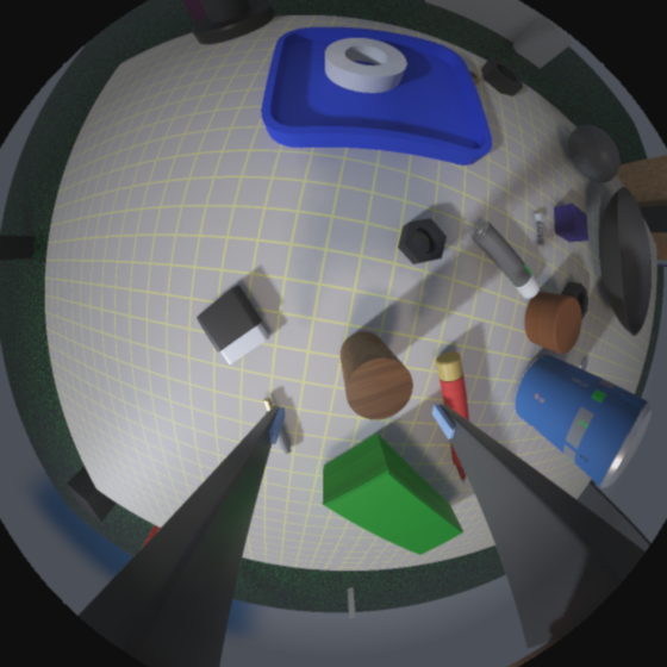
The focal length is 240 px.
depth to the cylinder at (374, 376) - 10 cm.
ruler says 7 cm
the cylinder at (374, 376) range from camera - 7 cm.
